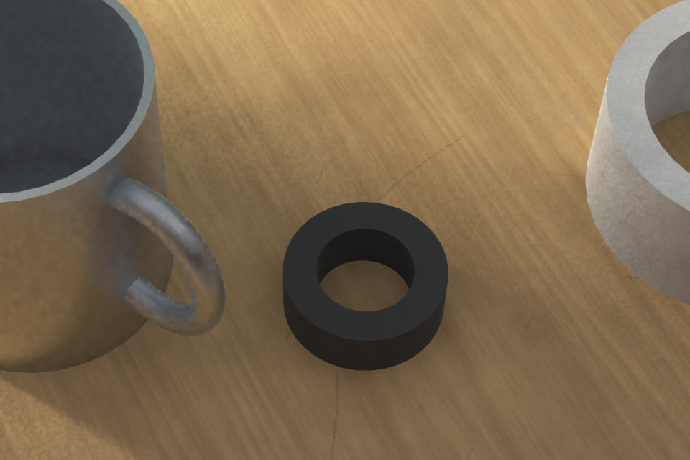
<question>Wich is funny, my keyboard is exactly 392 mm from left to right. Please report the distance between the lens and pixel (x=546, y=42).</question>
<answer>I'd say 632 mm.</answer>
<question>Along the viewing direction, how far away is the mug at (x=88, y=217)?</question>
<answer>Estimated at 490 mm.</answer>
